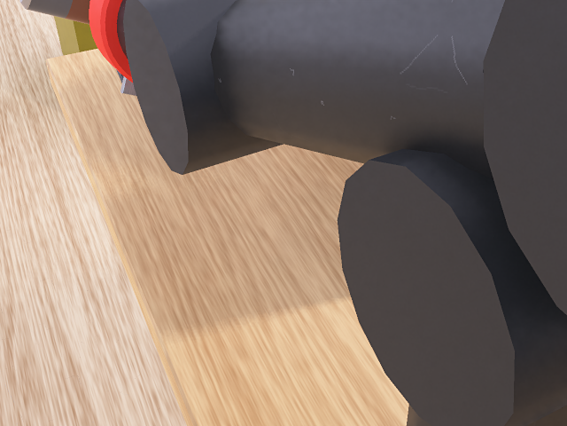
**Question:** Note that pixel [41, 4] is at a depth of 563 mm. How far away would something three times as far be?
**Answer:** 1689 mm

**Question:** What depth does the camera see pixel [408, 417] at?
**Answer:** ~272 mm

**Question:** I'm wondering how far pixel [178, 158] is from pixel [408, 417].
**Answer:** ~148 mm

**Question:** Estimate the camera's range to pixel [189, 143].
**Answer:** ~312 mm

